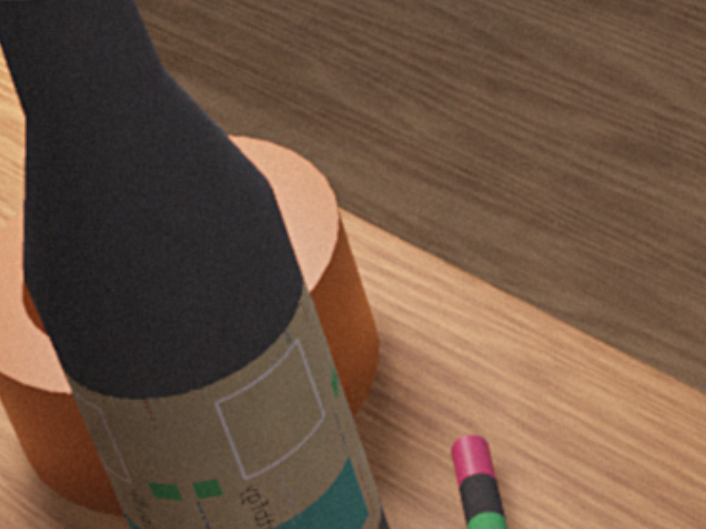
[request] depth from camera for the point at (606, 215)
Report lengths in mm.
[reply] Around 2006 millimeters.
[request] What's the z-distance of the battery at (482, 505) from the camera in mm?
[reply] Around 680 millimeters.
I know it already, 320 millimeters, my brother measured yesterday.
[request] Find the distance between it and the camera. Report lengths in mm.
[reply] 320 millimeters.
